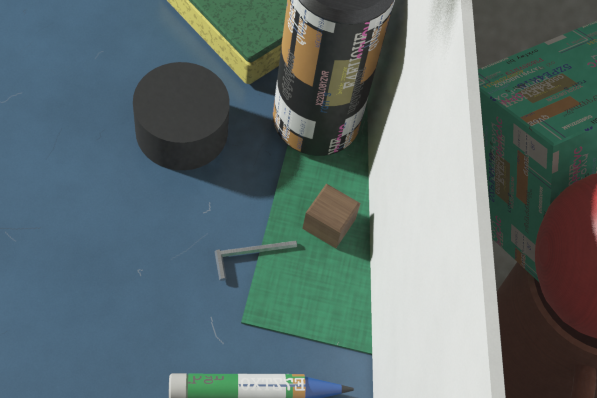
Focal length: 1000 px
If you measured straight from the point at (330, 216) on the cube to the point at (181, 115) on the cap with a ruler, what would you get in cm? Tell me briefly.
Just about 10.2cm.
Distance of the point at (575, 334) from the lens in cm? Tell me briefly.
I'd say 55.1cm.
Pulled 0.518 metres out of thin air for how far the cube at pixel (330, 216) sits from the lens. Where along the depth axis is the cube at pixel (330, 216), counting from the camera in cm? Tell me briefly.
I'd say 55.5cm.
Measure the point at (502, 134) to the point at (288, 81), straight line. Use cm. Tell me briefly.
15.8cm or so.
